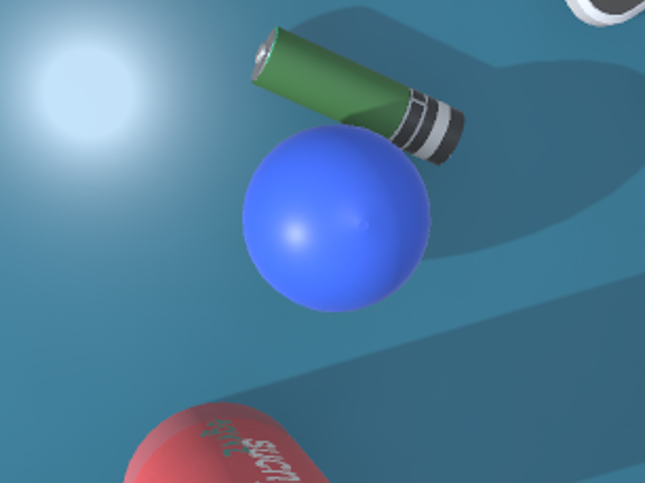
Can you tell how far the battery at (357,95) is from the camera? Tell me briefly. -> Close to 23.5 cm.
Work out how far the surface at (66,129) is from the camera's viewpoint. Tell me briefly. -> About 23.3 cm.
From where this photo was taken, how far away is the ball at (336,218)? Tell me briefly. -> Around 20.8 cm.
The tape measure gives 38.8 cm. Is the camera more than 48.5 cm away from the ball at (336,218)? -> no
